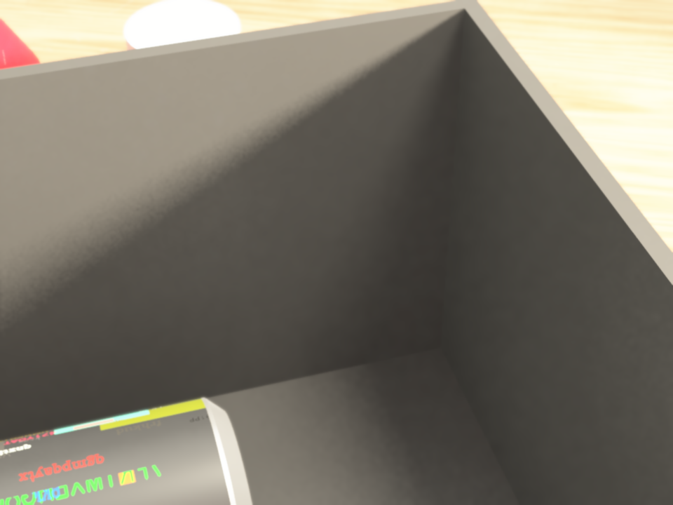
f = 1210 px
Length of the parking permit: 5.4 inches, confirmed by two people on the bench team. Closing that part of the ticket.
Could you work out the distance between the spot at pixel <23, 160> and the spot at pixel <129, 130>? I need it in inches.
1
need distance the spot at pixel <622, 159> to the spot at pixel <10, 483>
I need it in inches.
10.6
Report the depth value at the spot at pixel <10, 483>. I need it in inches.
10.5
